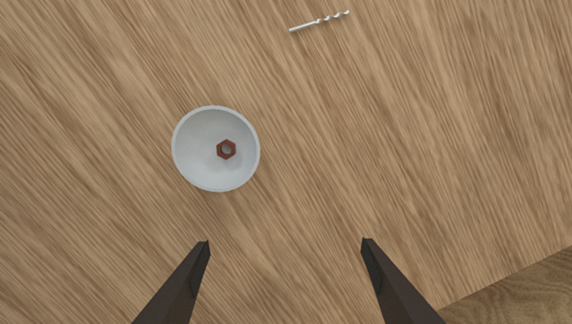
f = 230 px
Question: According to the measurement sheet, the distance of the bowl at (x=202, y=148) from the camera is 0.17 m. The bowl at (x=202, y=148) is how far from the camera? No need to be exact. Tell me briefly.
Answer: 0.17 m from the camera.

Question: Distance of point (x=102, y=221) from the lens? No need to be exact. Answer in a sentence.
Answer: The depth is 0.18 m.

